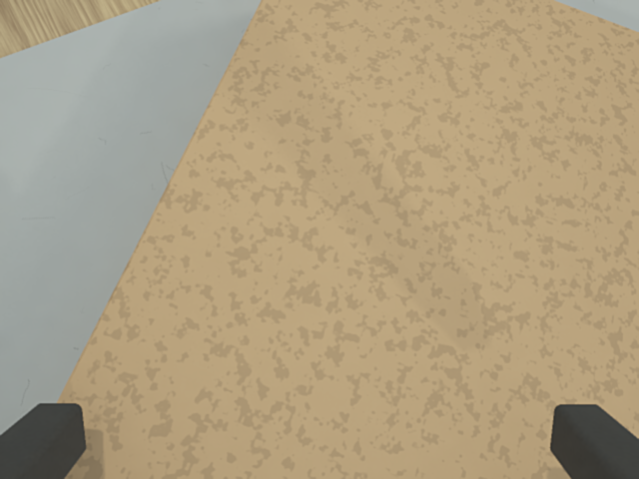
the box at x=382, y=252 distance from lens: 5.4 inches.
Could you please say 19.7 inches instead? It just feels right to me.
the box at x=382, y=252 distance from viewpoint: 5.4 inches.
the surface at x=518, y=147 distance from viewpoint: 6.1 inches.
